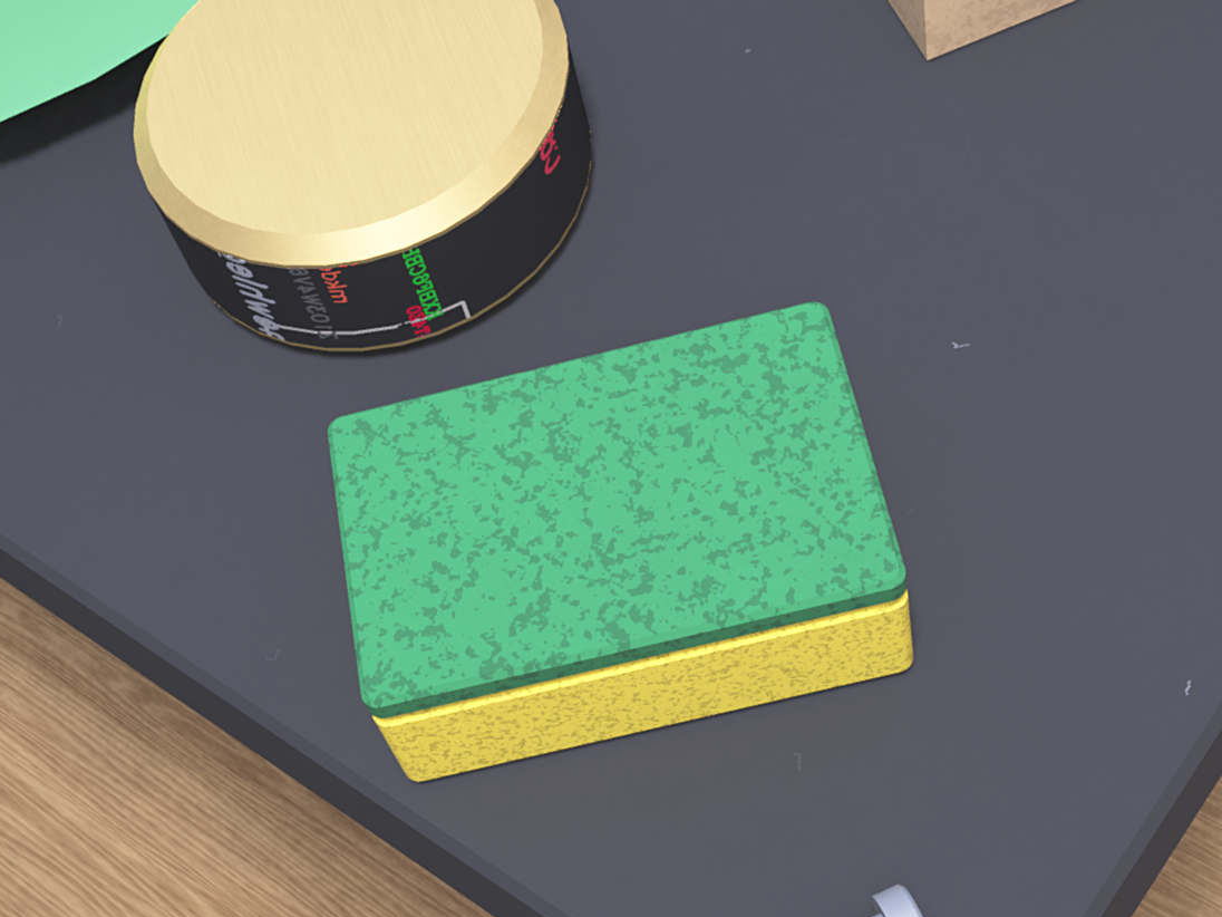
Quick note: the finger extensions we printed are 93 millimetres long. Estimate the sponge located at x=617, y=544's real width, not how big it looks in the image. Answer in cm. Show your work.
Distance from the camera ≈ 34.5 cm
Opposite edges: (350, 608), (878, 481)
Apparent size = √((878 - 350)² + (608 - 481)²) = 543 px
Focal length ≈ 2160 px
Actual size = distance from the camera × apparent size / focal length = 34.5 × 543 / 2160 = 8.7 cm
